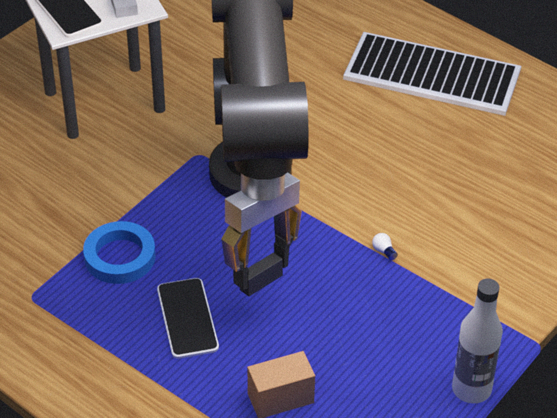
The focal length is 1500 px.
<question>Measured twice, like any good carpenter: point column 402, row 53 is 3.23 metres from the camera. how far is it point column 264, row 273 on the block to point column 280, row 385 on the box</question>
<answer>0.2 metres.</answer>
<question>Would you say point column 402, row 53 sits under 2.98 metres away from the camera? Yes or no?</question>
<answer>No.</answer>
